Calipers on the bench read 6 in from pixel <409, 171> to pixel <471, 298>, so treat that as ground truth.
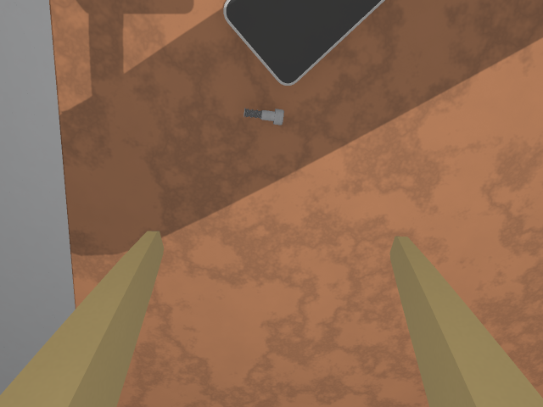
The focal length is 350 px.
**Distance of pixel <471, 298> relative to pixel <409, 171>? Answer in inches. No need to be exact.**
6 in.

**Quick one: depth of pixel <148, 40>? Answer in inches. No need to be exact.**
9 in.

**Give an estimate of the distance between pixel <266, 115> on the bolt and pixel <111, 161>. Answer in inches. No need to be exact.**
5 in.

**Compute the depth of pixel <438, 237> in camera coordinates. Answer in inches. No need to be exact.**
12 in.

